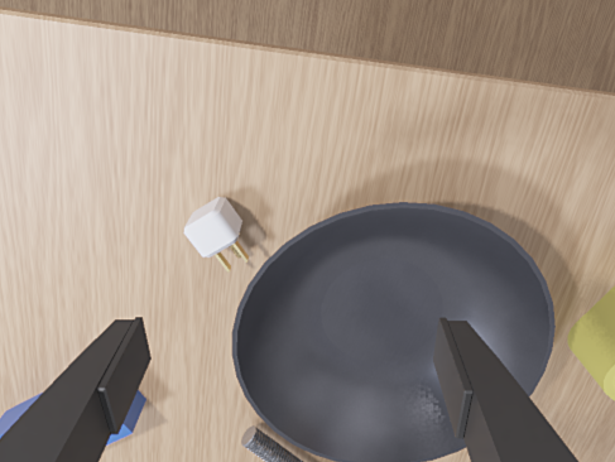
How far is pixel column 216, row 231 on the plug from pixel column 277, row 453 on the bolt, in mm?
183
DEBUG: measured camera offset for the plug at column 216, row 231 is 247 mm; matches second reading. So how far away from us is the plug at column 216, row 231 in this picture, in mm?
247
